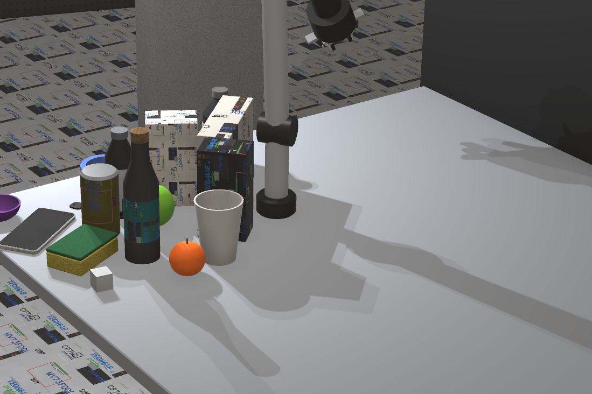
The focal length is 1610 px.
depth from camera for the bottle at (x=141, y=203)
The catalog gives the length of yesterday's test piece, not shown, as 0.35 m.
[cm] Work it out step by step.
Real size ≈ 23.7 cm
Edge pixels: (139, 127), (142, 263)
Apparent size = √((142 − 139)² + (263 − 127)²) = 136 px
Distance from the camera = focal length × real size / apparent size = 1610 × 23.7 / 136 = 280.6 cm
